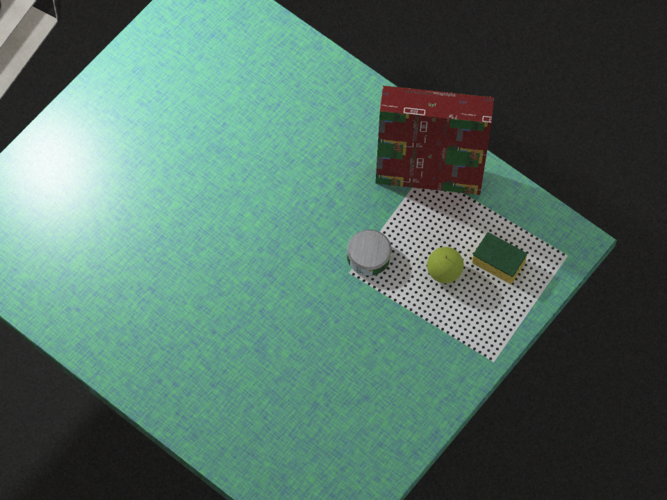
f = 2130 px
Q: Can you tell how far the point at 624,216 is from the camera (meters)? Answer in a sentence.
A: Seen from the camera, the point at 624,216 lies at a depth of 5.05 m.
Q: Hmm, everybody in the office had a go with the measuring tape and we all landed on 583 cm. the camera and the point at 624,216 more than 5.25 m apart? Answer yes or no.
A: yes
